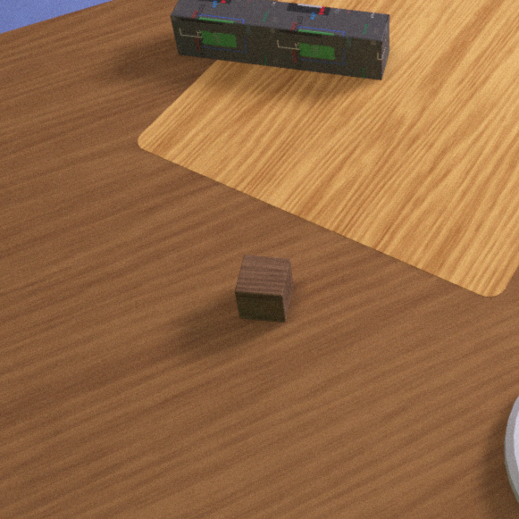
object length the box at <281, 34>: 20.1 cm
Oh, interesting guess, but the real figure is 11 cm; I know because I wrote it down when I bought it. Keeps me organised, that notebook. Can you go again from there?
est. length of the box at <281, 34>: 11 cm
